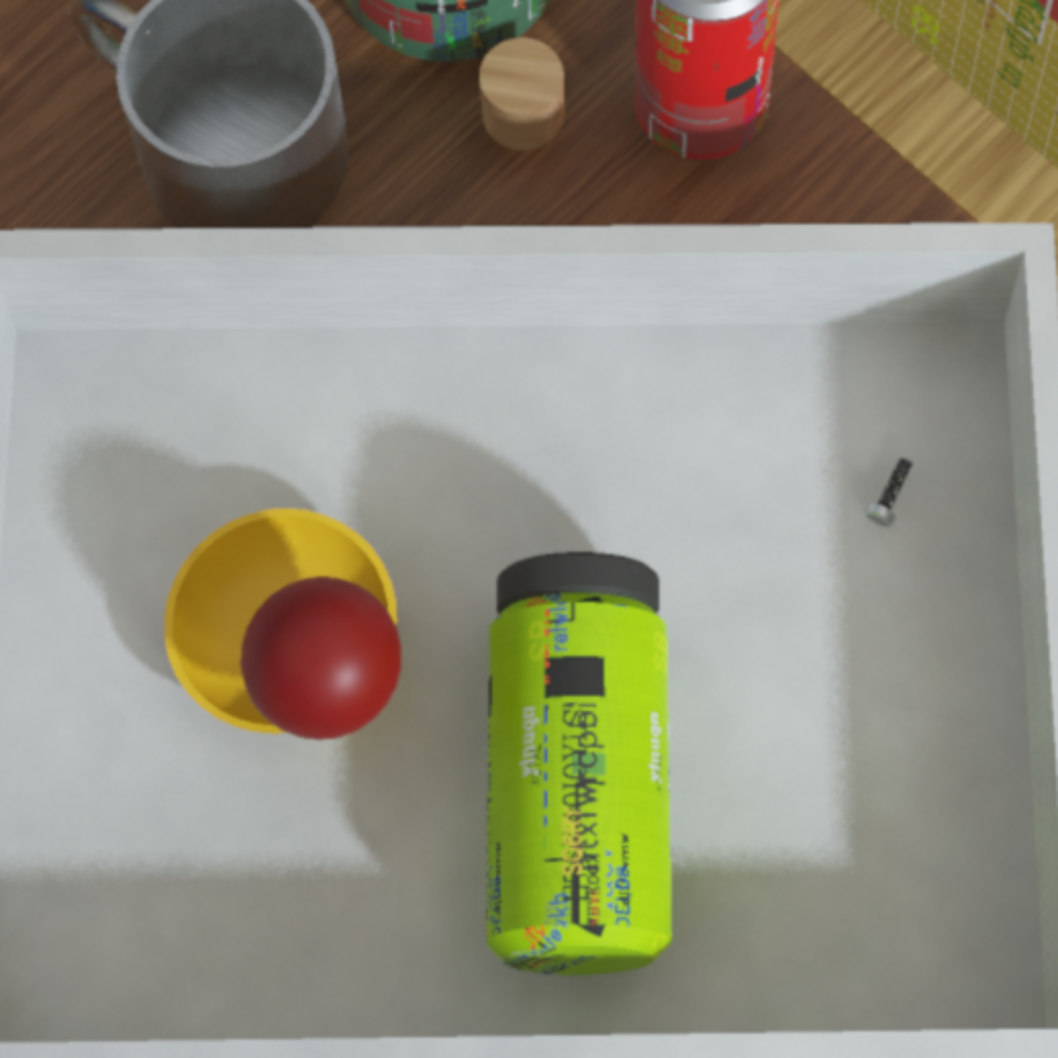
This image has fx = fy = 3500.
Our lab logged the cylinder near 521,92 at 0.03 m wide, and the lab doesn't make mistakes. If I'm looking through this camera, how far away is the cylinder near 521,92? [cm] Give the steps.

True span ≈ 3.0 cm (given)
Opposite edges: (483, 94), (562, 94)
Span in pixels = 562 − 483 = 79 px
Distance = focal length × true span ÷ span in pixels = 3500 × 3.0 ÷ 79 = 132.9 cm
